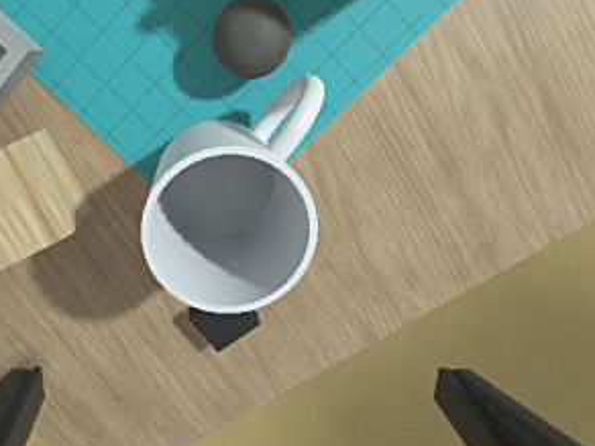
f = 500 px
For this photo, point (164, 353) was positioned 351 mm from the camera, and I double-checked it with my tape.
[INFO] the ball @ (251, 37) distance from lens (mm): 256
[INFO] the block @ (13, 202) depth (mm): 242
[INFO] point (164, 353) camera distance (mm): 351
